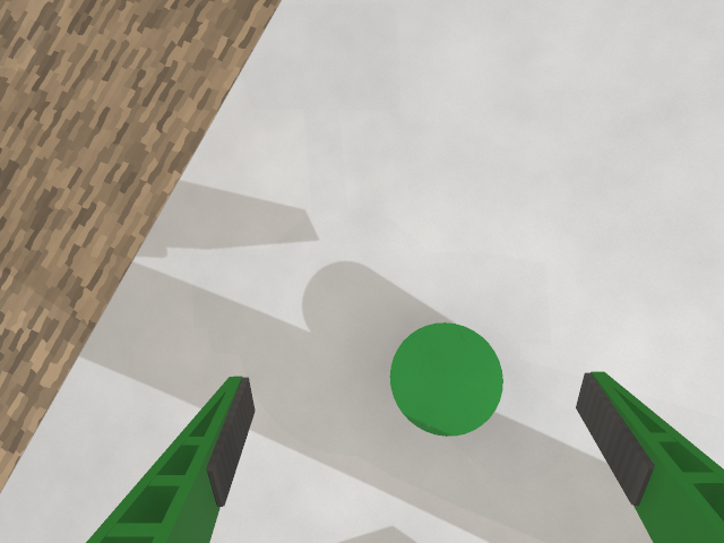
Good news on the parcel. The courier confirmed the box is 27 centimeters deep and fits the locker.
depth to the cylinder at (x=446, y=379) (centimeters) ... 17
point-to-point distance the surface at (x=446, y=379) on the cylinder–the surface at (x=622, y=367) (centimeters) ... 9
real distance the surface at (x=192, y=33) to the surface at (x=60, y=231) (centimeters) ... 67
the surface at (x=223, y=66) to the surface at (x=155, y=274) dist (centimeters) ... 114
